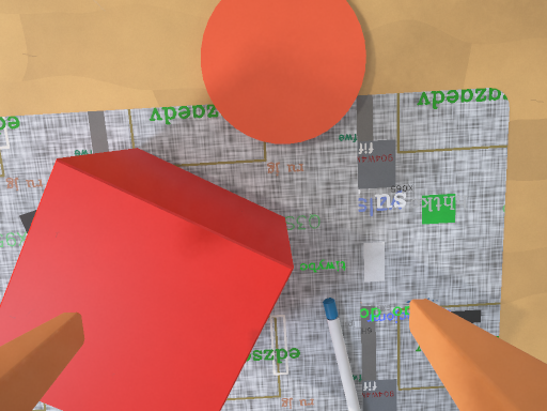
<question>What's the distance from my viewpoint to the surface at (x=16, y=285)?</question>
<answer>0.163 metres</answer>
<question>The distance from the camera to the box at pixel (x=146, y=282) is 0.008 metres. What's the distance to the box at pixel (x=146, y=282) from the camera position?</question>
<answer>That 0.008 metres doesn't fit this picture. I'd estimate 0.163 metres.</answer>
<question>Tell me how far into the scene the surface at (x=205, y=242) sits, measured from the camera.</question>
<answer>0.161 metres</answer>
